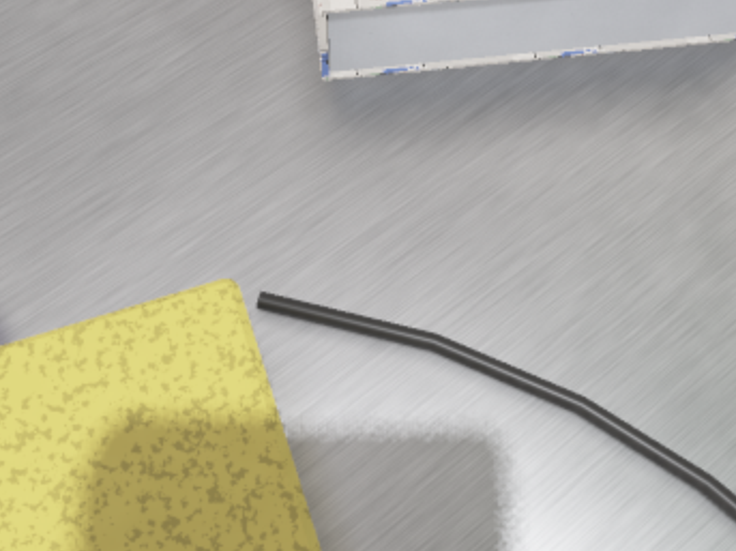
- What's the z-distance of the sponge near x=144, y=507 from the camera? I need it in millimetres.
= 175
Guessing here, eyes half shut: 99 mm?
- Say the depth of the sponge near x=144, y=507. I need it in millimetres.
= 175
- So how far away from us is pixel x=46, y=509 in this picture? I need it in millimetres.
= 174
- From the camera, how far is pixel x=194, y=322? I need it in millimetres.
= 190
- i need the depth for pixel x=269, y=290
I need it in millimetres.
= 237
